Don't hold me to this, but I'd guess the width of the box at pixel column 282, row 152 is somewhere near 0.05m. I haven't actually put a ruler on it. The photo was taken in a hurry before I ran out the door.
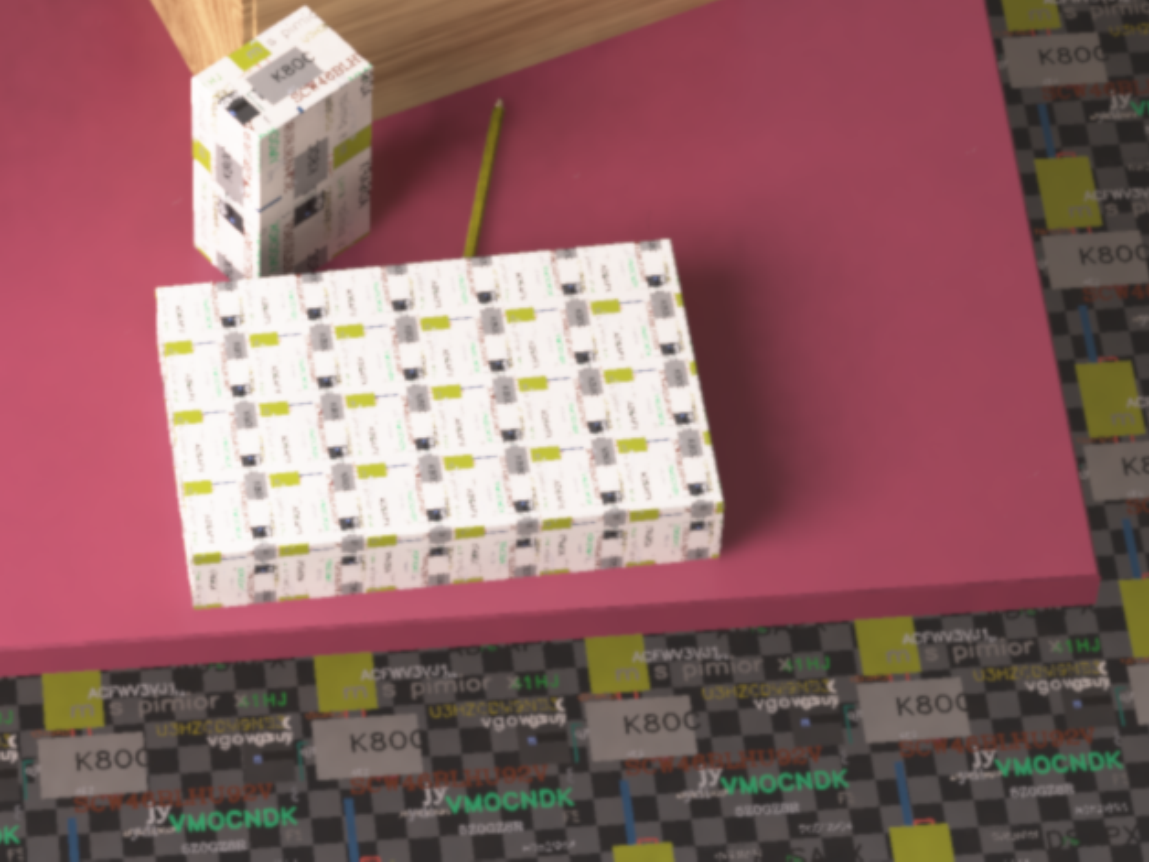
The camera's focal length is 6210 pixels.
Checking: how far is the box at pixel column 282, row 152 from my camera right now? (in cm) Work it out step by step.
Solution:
Physical span ≈ 10.5 cm
Edges: (194, 143), (370, 143)
Span in pixels = 370 − 194 = 176 px
Distance = focal length × physical span / span in pixels = 6210 × 10.5 / 176 = 370.5 cm
